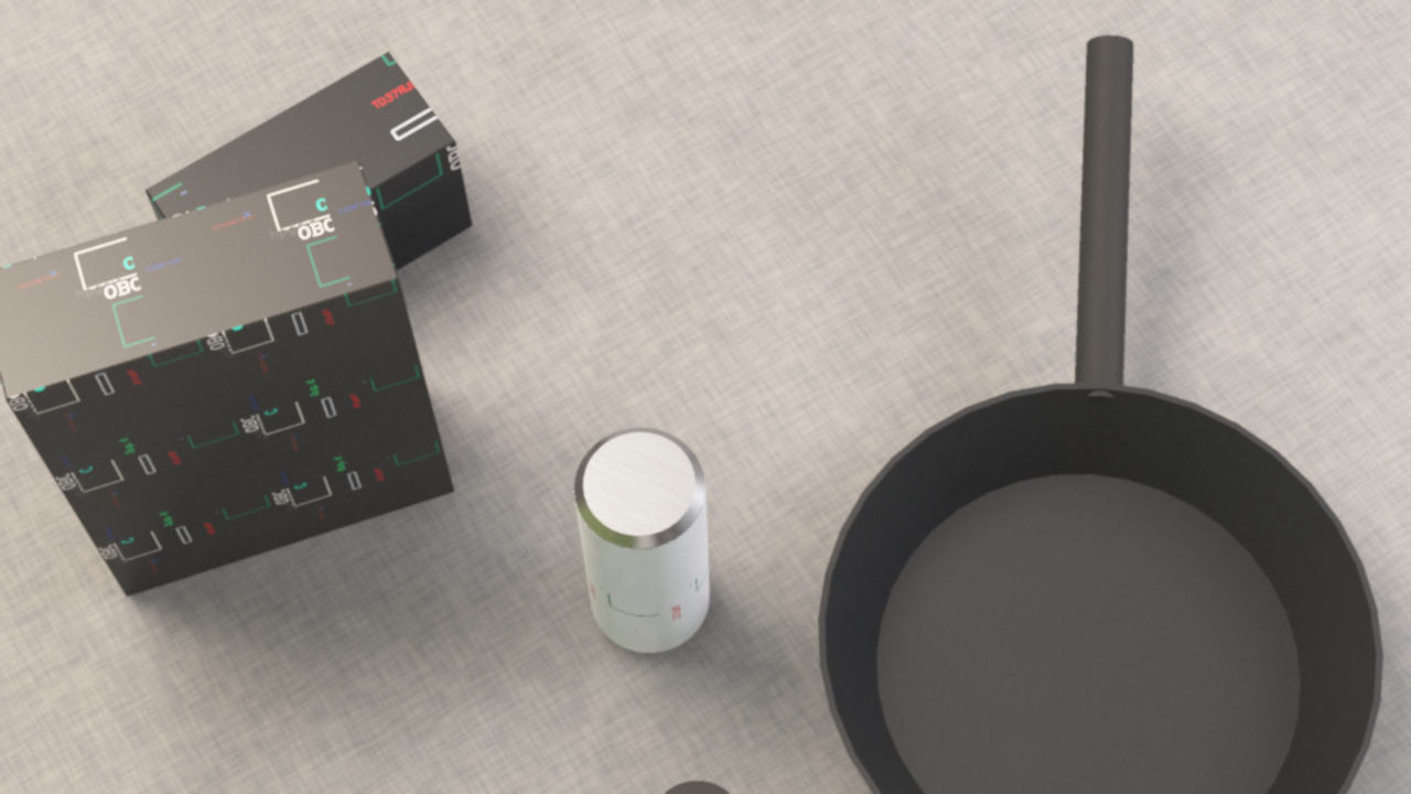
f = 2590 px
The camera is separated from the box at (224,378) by 101.8 cm.
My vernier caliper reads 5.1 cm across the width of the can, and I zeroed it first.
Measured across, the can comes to 5.1 cm.
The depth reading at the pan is 115.2 cm.
